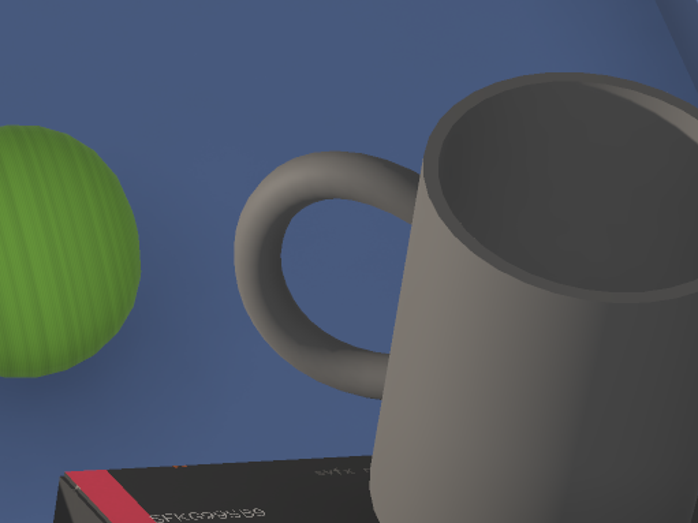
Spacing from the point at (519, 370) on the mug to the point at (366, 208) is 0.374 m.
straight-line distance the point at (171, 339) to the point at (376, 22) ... 0.158 m
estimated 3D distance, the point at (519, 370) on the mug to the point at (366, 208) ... 0.374 m
